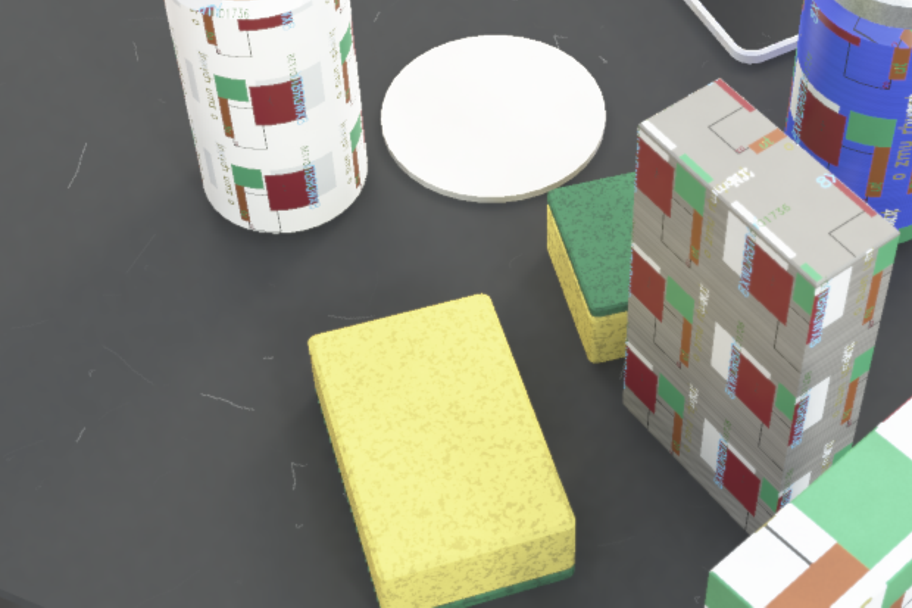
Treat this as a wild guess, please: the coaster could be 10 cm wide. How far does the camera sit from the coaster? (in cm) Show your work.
True span ≈ 10.2 cm
Edges: (381, 119), (603, 119)
Span in pixels = 603 − 381 = 222 px
Focal length ≈ 1850 px
Distance from the camera = focal length × true span ÷ span in pixels = 1850 × 10.2 ÷ 222 = 85.0 cm
